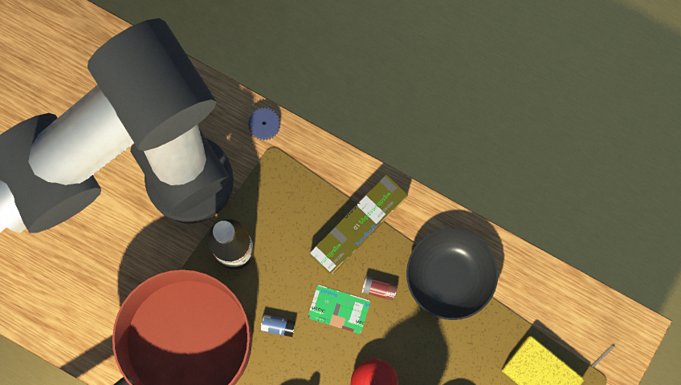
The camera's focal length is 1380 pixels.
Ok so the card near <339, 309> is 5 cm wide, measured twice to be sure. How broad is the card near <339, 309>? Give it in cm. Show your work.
True size = 5.0 cm (your figure)
No estimate is needed, so the answer is 5.0 cm.
